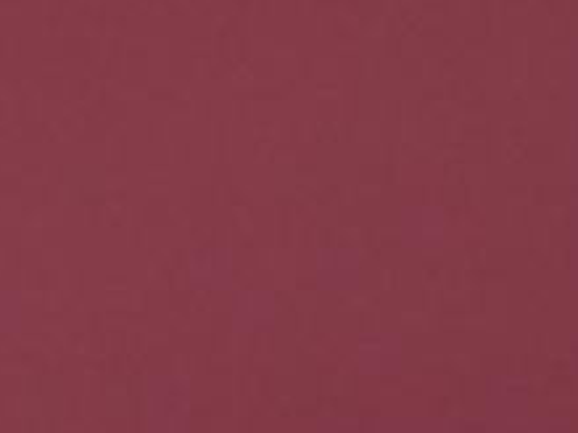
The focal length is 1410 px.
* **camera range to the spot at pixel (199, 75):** 30.5 centimeters
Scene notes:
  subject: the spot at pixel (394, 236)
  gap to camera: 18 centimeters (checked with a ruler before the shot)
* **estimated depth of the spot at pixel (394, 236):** 18 centimeters
